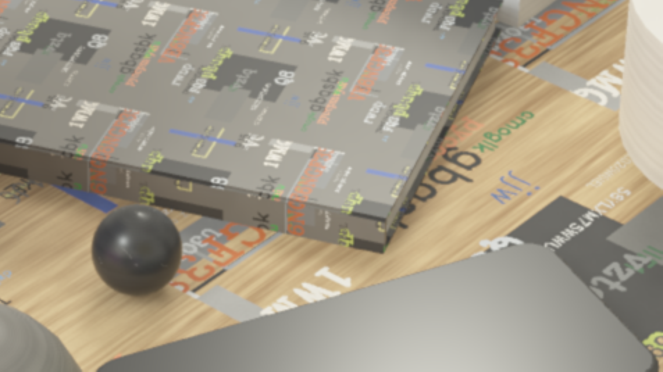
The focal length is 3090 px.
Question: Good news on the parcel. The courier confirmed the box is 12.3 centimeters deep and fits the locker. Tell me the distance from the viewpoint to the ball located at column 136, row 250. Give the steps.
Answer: True span: about 2.6 cm
Opposite edges: (91, 249), (182, 249)
Apparent span = 182 - 91 = 91 px
Distance = focal length * true span / apparent span = 3090 * 2.6 / 91 = 88.3 cm
